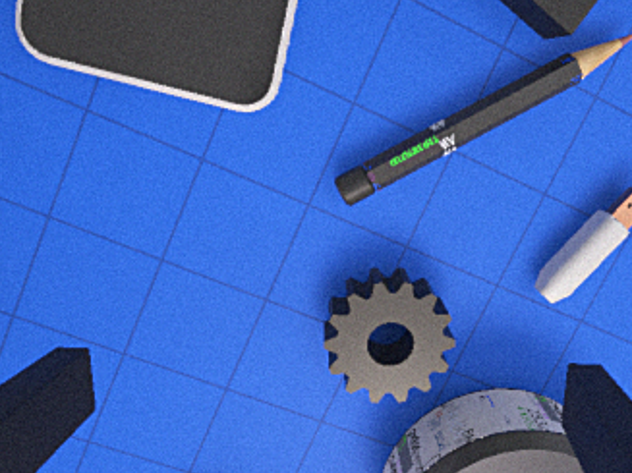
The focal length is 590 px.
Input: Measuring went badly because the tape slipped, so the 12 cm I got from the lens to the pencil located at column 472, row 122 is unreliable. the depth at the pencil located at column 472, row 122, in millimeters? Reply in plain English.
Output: The camera is 175 mm from the pencil located at column 472, row 122.
